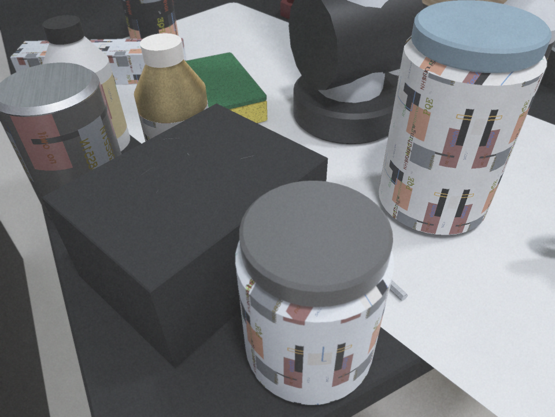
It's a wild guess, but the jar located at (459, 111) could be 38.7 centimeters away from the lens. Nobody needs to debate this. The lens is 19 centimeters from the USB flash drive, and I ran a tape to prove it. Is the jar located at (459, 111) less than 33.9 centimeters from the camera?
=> Yes.
